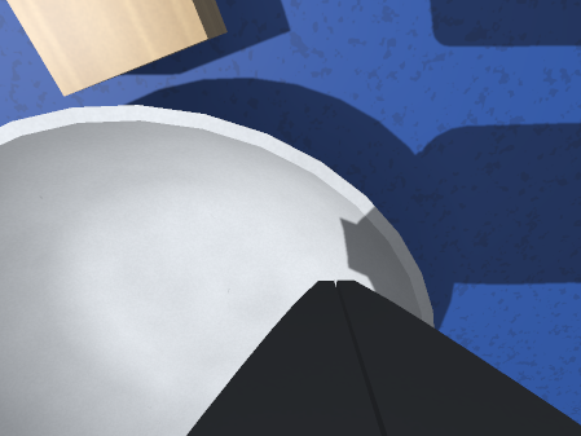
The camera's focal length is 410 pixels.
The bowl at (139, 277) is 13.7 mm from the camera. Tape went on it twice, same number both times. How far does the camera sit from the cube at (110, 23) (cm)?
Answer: 7.8 cm.
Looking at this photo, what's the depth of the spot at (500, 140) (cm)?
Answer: About 12.3 cm from the camera.
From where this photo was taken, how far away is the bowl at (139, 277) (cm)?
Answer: Roughly 13.7 cm. The 13.7 mm figure must have the wrong number or unit.
